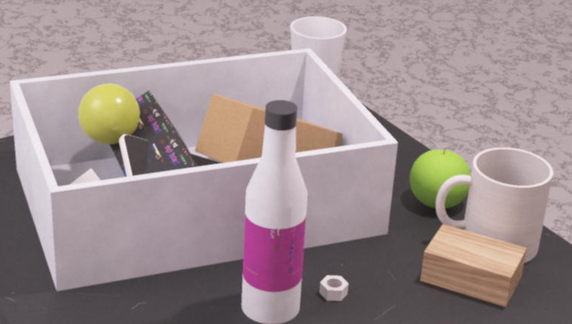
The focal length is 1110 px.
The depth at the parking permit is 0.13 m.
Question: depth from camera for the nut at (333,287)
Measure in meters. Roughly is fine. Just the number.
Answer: 1.16

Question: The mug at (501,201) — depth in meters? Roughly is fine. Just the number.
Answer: 1.2

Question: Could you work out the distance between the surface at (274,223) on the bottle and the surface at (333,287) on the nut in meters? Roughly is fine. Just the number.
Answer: 0.13

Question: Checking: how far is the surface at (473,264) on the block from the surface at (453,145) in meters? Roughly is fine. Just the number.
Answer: 2

